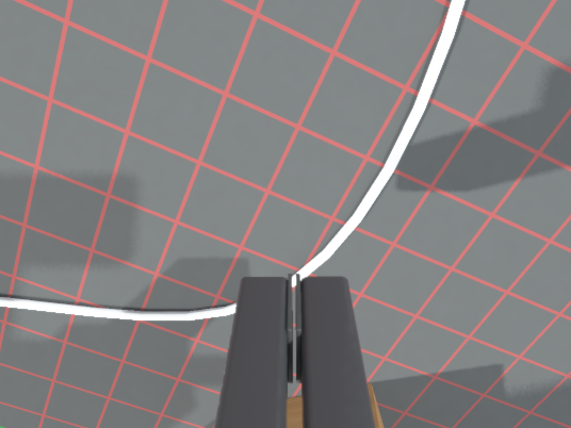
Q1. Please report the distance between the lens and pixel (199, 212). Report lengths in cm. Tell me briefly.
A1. I'd say 18.5 centimeters.

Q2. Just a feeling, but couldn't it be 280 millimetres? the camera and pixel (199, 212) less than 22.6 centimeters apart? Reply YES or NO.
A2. YES

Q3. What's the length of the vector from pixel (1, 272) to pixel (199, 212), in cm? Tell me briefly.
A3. The distance is about 9.8 centimeters.

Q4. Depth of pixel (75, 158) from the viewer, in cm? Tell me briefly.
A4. It's 17.5 centimeters away.

